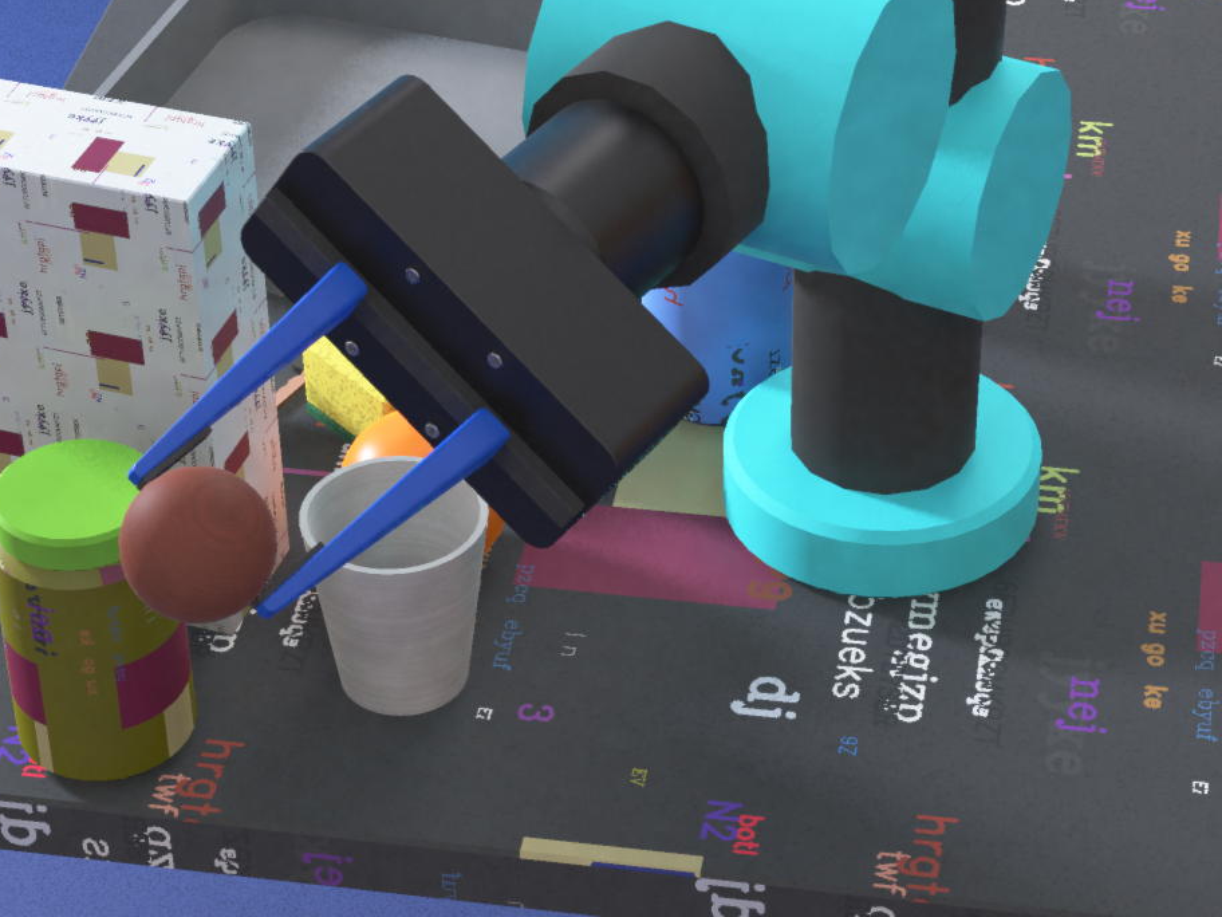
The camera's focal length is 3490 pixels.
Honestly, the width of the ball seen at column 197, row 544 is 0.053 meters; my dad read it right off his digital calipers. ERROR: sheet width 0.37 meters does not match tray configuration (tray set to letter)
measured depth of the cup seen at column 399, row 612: 1.674 meters
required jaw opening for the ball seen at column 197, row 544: 0.053 meters
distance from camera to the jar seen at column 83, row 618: 1.624 meters
